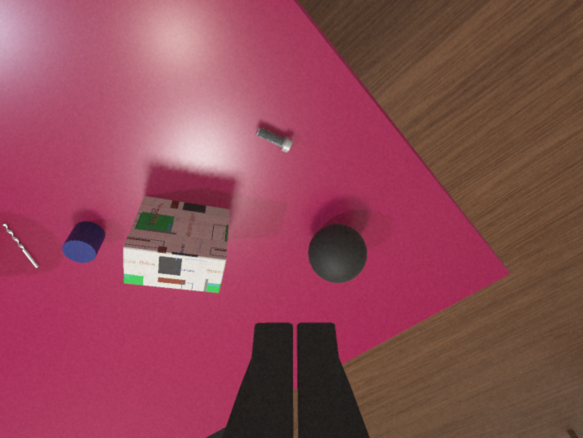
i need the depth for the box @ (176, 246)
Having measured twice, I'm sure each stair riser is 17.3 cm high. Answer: 28 cm.
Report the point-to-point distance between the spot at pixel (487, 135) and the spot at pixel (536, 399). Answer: 199.4 cm.
